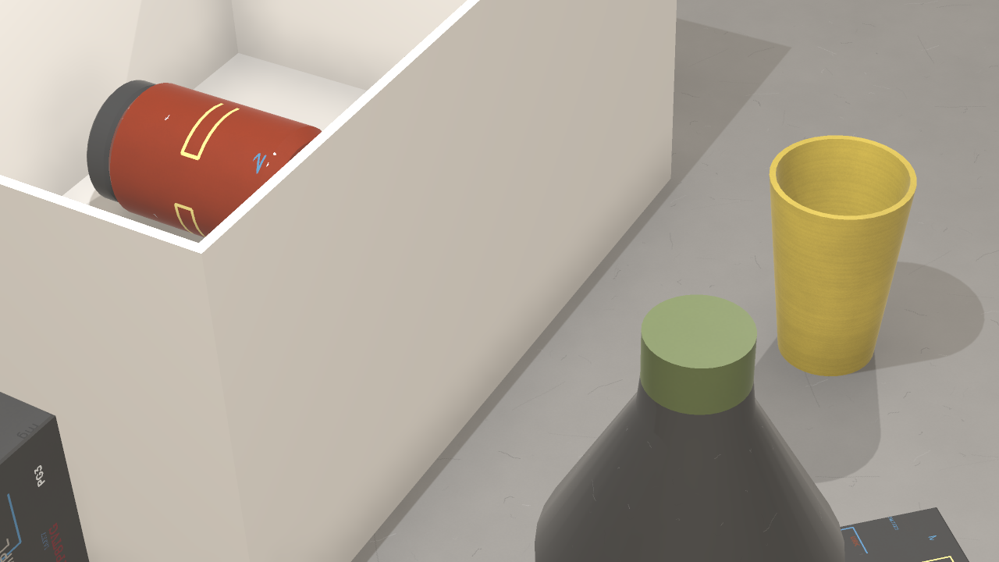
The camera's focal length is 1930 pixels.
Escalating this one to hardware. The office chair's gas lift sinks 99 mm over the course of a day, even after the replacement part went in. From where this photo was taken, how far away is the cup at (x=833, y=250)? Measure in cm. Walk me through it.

Actual size ≈ 5.8 cm
Endpoints: (773, 255), (897, 255)
Size in the image = 897 - 773 = 124 px
Depth = focal length × actual size / size in the image = 1930 × 5.8 / 124 = 90.3 cm
